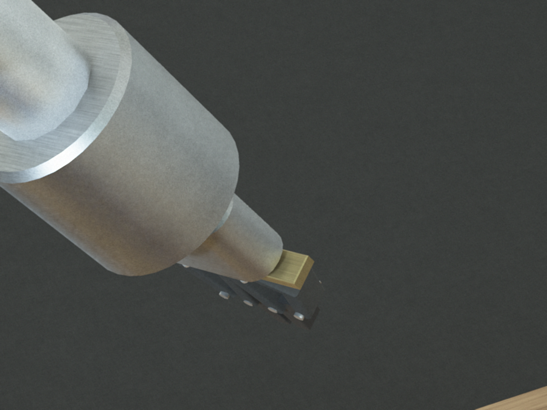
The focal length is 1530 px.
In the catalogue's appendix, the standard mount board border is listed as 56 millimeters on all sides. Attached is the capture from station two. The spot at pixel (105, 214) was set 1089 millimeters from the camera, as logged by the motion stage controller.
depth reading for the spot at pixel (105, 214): 1089 millimeters.
